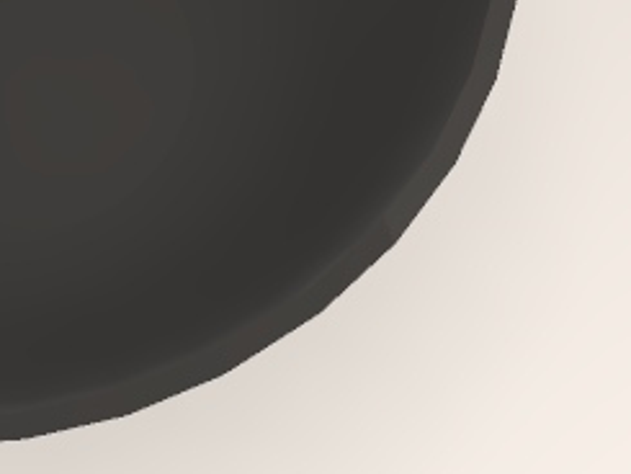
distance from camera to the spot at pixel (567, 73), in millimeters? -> Approx. 219 mm.
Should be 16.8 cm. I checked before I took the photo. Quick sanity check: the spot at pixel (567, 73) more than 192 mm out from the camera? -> No.
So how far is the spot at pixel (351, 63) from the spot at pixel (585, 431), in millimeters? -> Approx. 47 mm.
